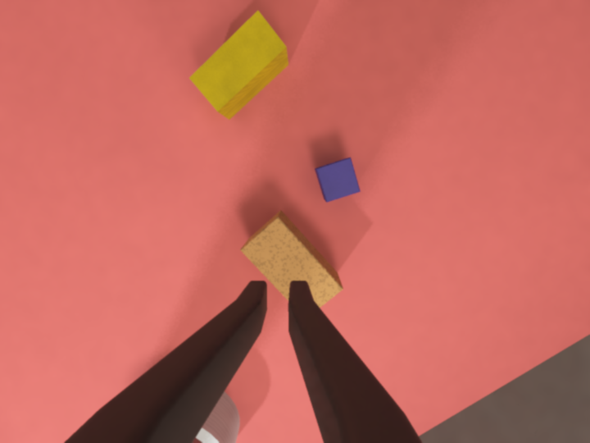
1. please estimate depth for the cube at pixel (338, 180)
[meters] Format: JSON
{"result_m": 0.226}
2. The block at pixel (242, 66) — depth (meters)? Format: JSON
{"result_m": 0.205}
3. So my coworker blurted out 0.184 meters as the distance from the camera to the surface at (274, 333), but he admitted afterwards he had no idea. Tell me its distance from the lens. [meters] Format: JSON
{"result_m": 0.284}
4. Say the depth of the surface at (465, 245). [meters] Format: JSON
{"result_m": 0.263}
